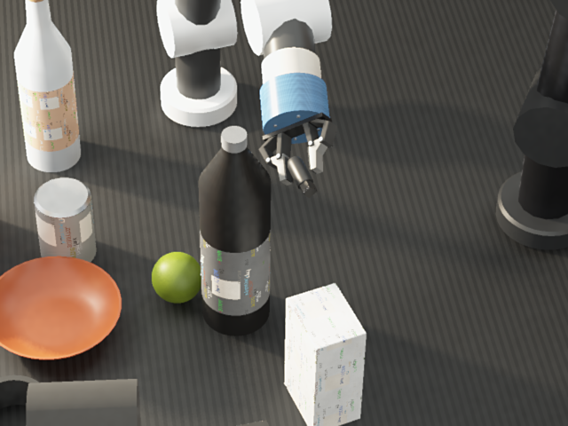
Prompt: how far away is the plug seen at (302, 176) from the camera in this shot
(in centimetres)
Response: 205 centimeters.

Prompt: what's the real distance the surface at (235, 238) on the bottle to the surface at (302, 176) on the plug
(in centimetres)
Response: 11 centimeters.

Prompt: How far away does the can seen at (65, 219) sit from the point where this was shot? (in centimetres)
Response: 221 centimeters.

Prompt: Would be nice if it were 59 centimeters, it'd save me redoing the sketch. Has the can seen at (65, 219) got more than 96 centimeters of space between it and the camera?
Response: Yep.

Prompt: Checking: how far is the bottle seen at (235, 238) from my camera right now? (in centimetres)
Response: 208 centimeters.

